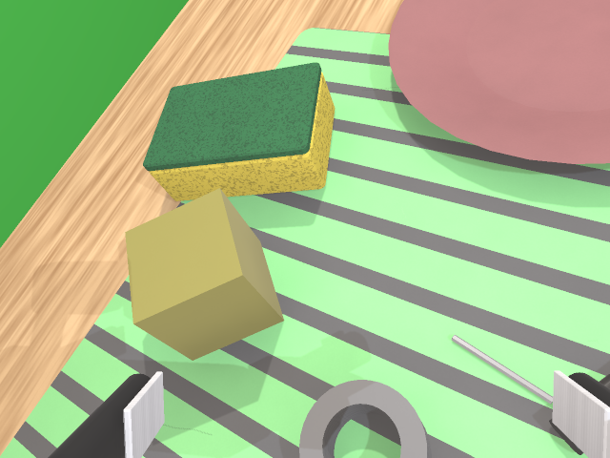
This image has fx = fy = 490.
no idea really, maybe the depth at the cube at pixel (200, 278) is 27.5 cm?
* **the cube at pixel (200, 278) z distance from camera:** 21.8 cm
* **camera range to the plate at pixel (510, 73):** 29.1 cm
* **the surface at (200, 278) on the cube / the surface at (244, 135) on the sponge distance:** 10 cm
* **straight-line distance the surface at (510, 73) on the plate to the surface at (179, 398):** 26.3 cm
